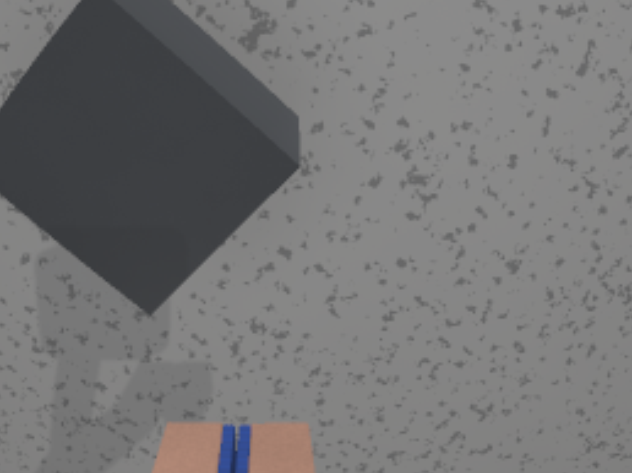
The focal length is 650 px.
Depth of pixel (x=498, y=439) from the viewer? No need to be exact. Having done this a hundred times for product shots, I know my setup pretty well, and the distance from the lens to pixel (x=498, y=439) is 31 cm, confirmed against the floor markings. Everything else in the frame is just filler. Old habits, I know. 31 cm
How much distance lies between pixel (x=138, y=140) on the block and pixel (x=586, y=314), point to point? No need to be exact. 21 cm
